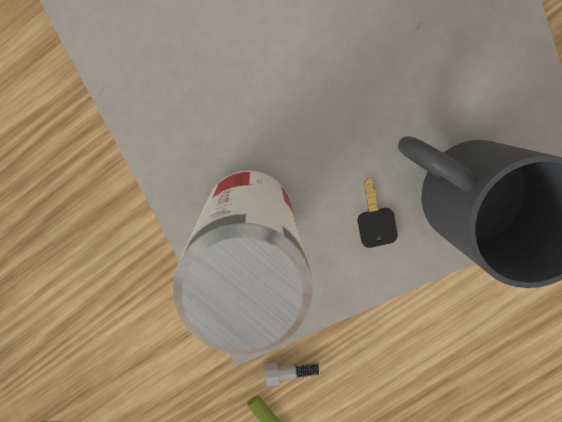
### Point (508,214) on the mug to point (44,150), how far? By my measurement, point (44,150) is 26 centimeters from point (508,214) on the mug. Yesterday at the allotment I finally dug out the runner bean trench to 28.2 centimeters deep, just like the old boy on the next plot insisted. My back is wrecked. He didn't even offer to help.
26 centimeters.

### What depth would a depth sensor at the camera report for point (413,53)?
27.3 centimeters.

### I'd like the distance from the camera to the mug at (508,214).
29.2 centimeters.

